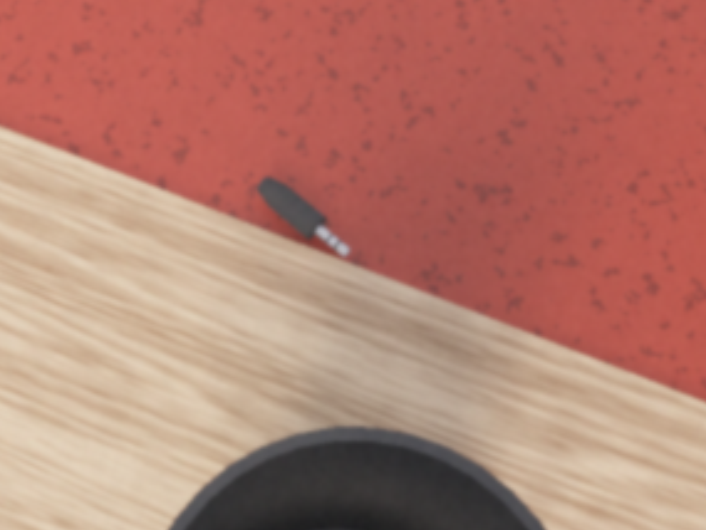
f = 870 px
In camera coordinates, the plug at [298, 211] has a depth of 11.9 inches.
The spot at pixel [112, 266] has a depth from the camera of 11.7 inches.
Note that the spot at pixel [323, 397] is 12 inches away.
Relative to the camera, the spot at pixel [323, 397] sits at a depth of 12 inches.
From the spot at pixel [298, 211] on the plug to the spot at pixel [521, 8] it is 5 inches.
